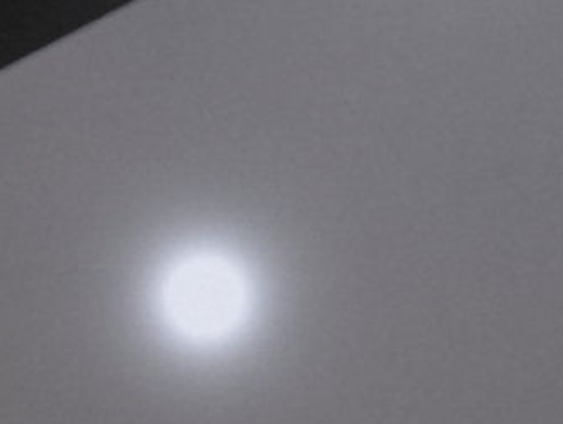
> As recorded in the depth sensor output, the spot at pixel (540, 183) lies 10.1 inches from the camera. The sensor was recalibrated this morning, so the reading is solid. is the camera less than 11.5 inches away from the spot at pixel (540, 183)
Yes.
